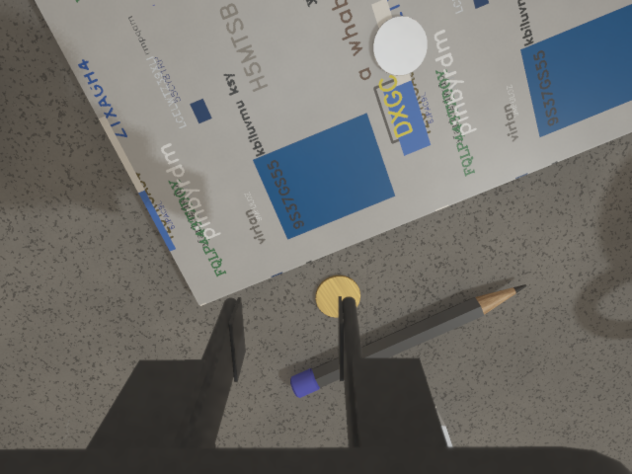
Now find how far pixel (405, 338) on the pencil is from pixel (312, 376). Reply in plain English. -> Roughly 45 mm in a straight line.
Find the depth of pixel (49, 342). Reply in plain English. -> 206 mm, roughly.
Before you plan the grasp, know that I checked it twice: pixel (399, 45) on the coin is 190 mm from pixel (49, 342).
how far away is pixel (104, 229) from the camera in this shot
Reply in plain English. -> 194 mm from the camera.
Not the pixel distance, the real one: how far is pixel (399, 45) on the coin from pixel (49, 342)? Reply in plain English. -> According to the information above, 190 mm.
